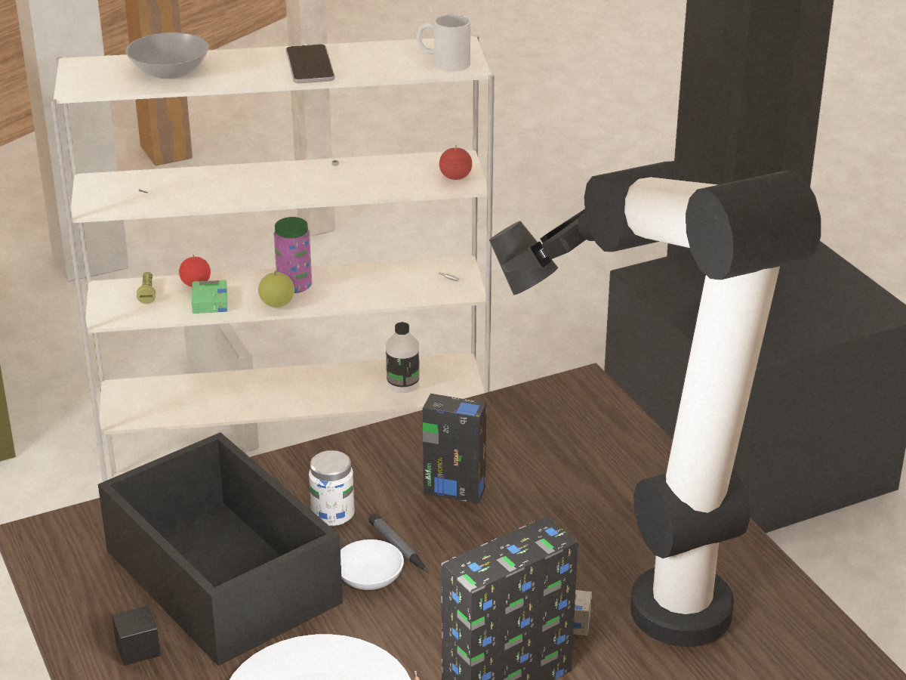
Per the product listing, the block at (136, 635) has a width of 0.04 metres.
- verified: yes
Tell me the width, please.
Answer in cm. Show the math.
Physical span ≈ 4.0 cm (from the question)
No estimate is needed, so the answer is 4.0 cm.
